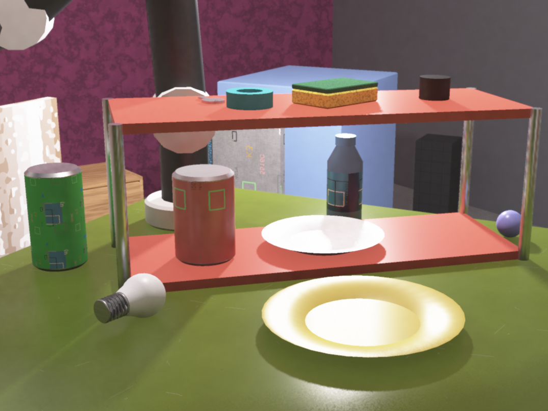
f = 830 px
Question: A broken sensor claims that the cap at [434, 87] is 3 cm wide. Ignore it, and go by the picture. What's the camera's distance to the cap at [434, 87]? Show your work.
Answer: Physical size ≈ 4.0 cm
Edges: (419, 87), (450, 88)
Size in the image = √((450 − 419)² + (88 − 87)²) = 31 px
Distance = focal length × physical size ÷ size in the image = 830 × 4.0 ÷ 31 = 107.1 cm
